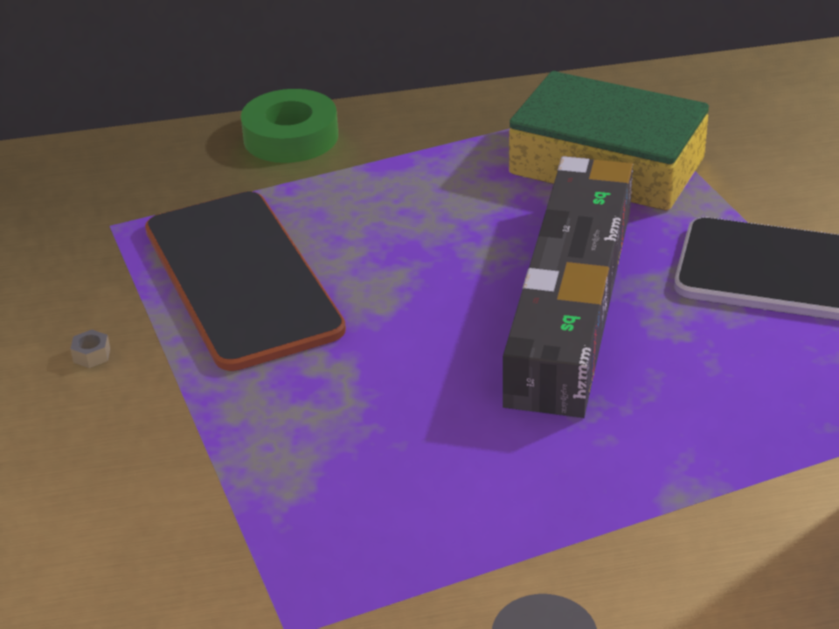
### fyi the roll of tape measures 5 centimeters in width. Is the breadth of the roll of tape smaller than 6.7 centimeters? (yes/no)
Yes

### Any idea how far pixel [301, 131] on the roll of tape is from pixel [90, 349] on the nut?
Approx. 18.9 centimeters

